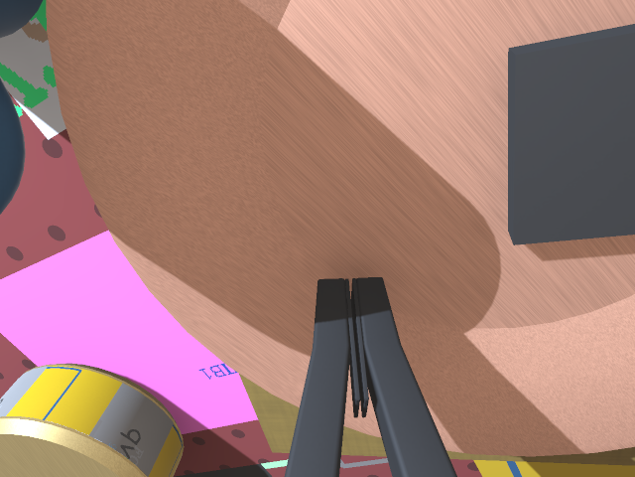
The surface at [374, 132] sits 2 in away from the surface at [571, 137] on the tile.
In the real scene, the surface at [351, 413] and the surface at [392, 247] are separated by 3 in, point to point.
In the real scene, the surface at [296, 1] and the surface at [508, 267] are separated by 4 in, point to point.
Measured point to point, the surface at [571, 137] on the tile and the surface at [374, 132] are 2 in apart.
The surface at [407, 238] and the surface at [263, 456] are 6 in apart.
